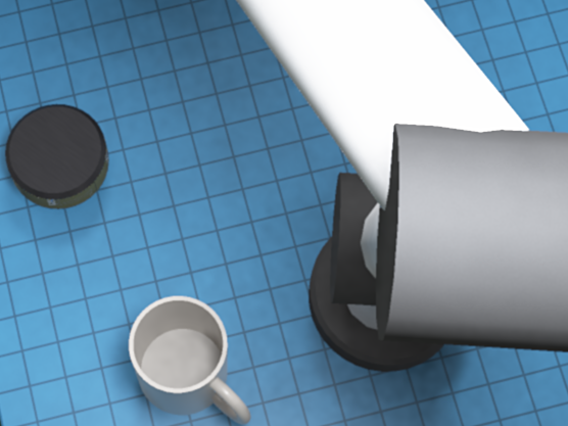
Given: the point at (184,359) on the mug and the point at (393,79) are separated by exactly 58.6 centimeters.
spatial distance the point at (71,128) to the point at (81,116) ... 1.3 centimeters.
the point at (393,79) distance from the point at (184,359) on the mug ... 58.6 centimeters.
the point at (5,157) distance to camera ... 120 centimeters.
